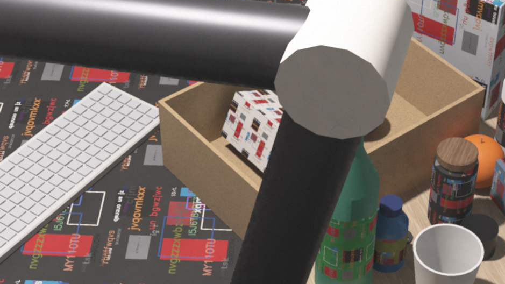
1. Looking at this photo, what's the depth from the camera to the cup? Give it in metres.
1.59 m
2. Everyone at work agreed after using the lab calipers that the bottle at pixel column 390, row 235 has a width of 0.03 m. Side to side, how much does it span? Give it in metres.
0.03 m
